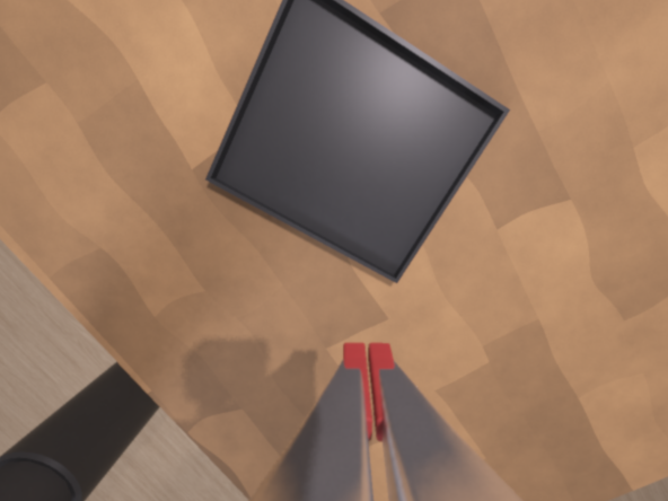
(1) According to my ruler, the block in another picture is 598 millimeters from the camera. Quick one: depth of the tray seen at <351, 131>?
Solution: 197 millimeters
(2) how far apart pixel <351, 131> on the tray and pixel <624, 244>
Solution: 237 millimeters
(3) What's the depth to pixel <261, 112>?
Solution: 196 millimeters
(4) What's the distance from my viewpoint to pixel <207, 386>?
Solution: 265 millimeters
